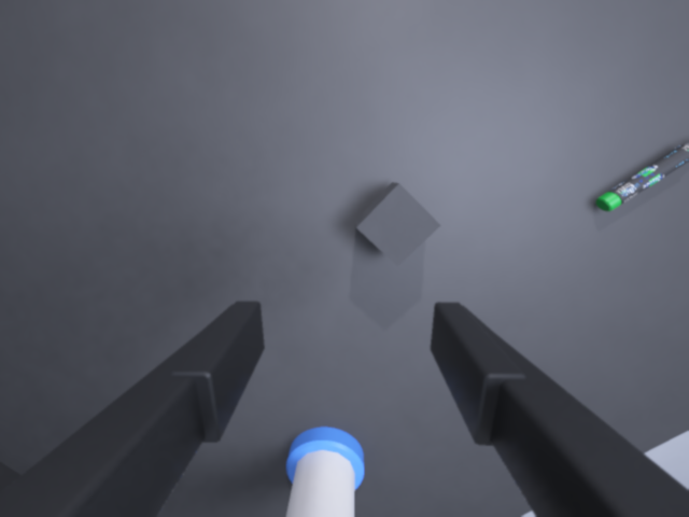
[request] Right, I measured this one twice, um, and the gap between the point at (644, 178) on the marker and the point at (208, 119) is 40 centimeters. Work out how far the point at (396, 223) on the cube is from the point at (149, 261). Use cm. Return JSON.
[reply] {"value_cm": 27}
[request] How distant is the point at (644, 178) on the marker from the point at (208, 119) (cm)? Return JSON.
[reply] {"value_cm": 40}
